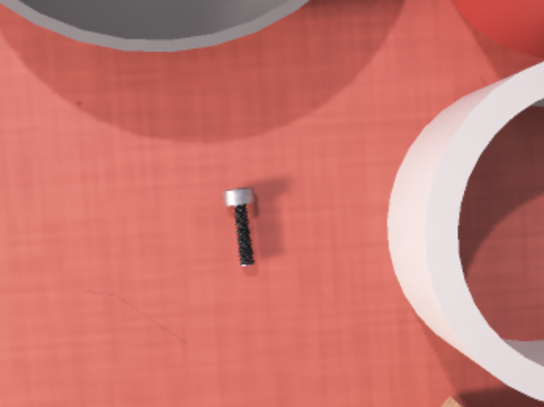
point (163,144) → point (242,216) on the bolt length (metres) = 0.033
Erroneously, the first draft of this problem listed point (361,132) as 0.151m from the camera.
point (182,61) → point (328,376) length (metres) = 0.109
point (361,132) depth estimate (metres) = 0.236
